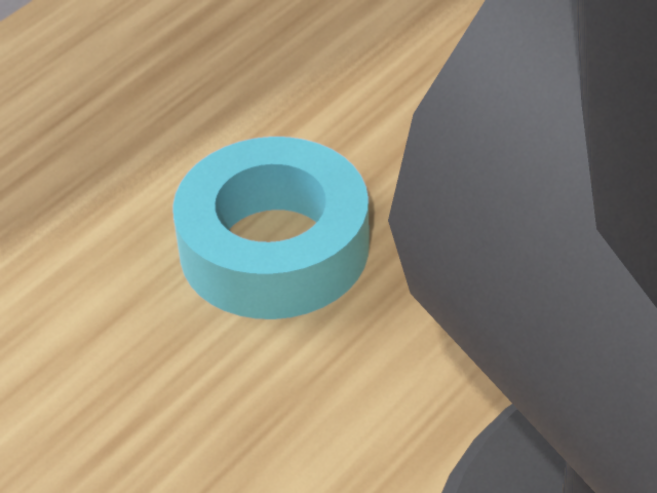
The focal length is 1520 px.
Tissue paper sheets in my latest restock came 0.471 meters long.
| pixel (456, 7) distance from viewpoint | 0.528 meters. |
